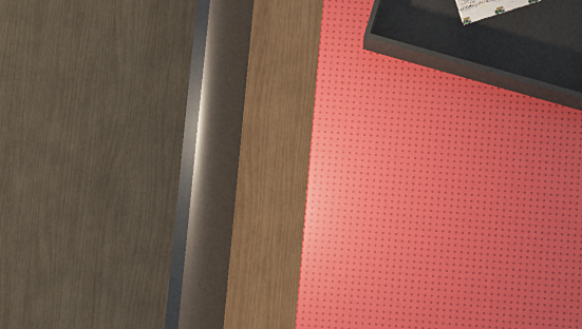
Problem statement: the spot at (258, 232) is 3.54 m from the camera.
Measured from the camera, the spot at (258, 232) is 3.54 m away.
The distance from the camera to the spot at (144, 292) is 3.52 m.
